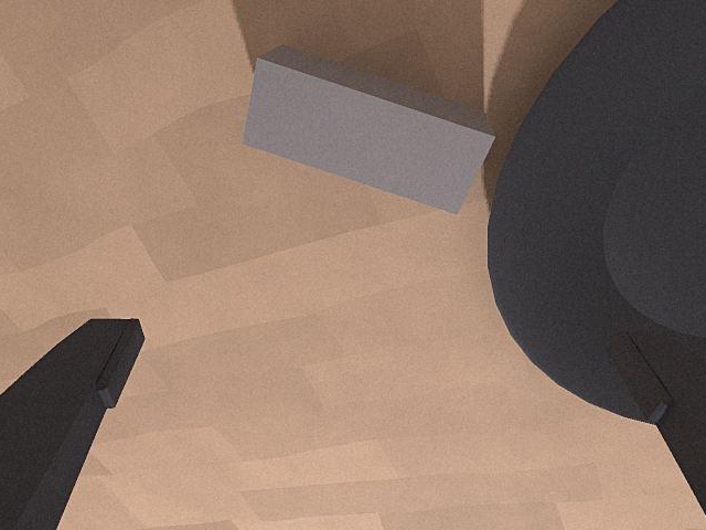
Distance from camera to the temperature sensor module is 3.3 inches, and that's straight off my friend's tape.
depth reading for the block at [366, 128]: 6.9 inches
